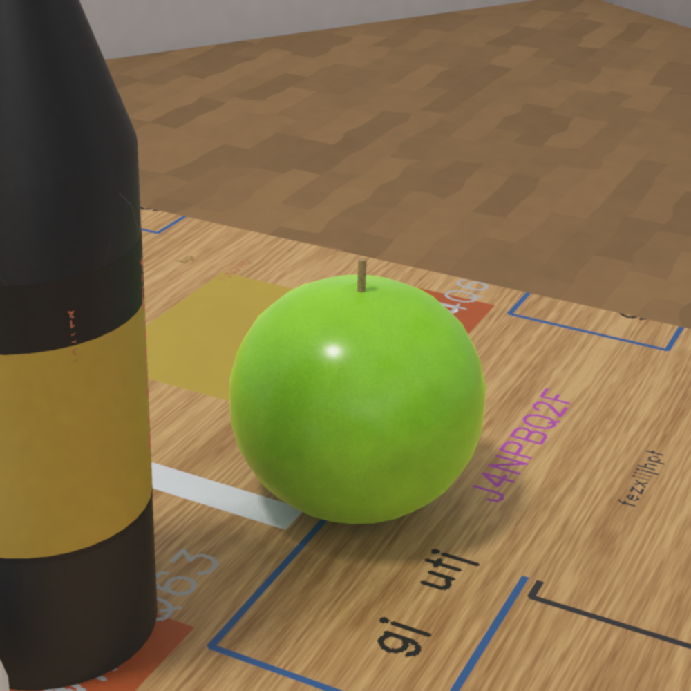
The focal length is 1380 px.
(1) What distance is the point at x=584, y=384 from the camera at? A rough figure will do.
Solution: Approximately 51 cm.
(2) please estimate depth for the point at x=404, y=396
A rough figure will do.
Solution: About 39 cm from the camera.
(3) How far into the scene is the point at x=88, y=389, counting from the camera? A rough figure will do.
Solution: Roughly 32 cm.
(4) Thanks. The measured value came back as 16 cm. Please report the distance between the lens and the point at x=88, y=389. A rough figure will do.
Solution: The answer is 16 cm.
